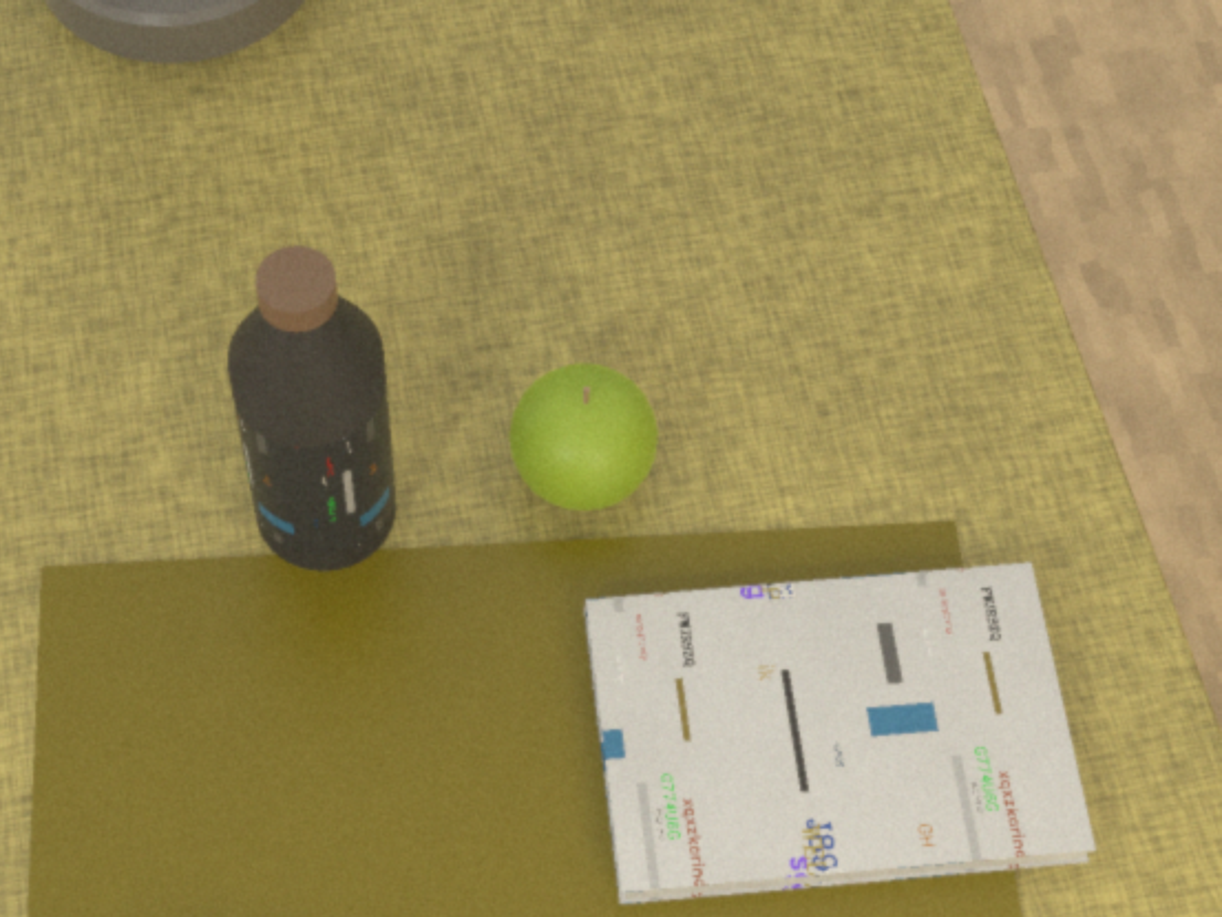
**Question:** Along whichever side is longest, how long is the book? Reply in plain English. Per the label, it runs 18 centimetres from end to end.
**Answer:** It's 18 centimetres.

